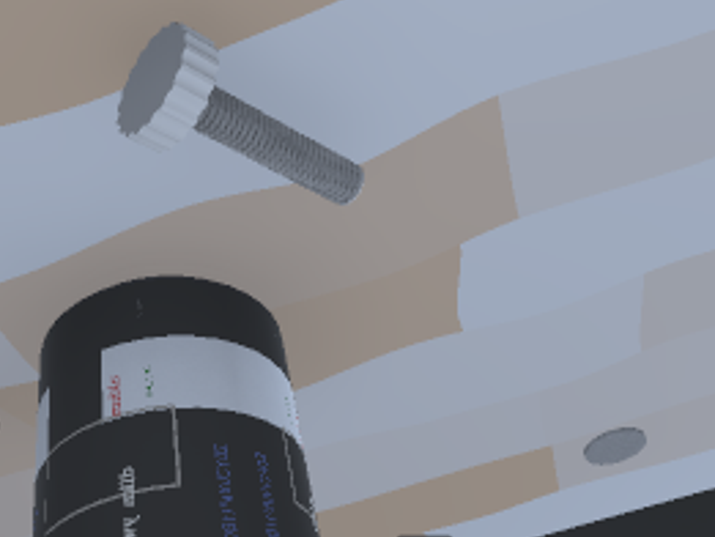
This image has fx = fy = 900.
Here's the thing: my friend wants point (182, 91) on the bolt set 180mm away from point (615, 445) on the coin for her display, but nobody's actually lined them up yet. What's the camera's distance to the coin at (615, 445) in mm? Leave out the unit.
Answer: 335
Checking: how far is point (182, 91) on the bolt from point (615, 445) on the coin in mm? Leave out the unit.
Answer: 236
